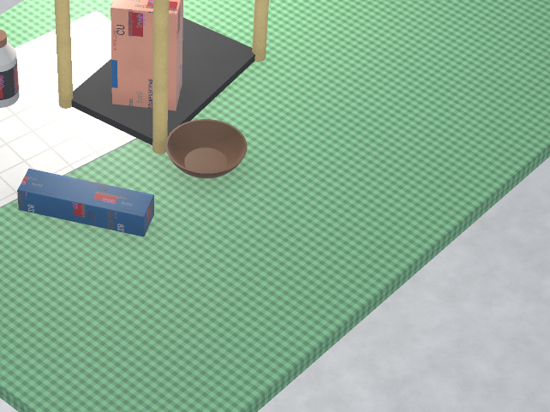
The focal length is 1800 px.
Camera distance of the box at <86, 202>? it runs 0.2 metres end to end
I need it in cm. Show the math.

Physical size ≈ 20.0 cm (as stated)
Edge pixels: (18, 188), (153, 216)
Size in pixels = √((153 - 18)² + (216 - 188)²) = 138 px
Distance from the camera = focal length × physical size / size in pixels = 1800 × 20.0 / 138 = 260.9 cm
